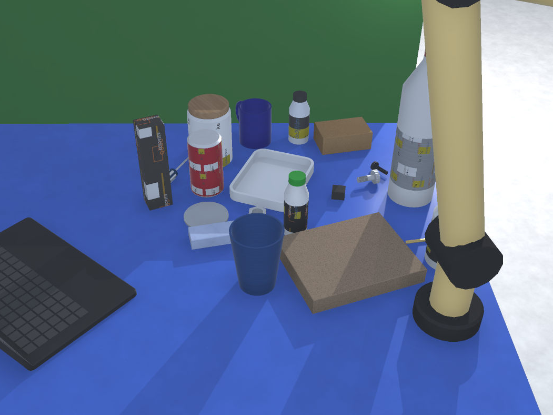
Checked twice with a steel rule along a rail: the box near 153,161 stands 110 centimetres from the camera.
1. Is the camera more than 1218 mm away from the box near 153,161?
no
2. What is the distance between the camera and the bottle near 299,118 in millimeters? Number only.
1297
